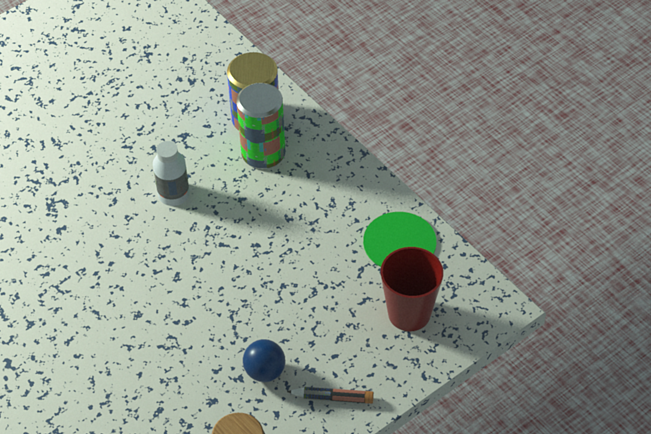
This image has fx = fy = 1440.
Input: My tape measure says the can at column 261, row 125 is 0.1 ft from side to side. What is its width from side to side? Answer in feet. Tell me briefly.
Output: 0.1 ft
